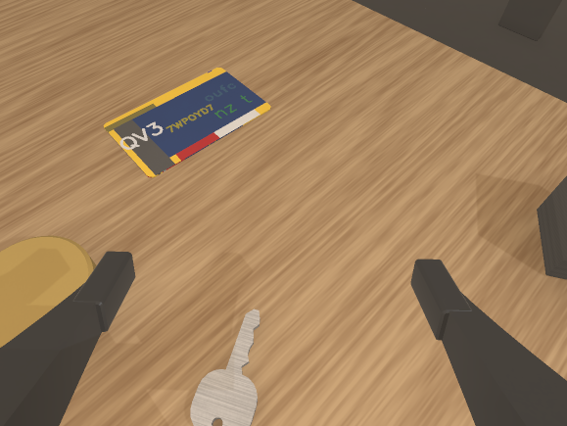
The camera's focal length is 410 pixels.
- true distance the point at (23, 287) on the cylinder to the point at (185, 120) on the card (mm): 127
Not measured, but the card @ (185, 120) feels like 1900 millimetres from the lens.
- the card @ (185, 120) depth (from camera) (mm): 242
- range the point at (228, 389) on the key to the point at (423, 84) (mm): 216
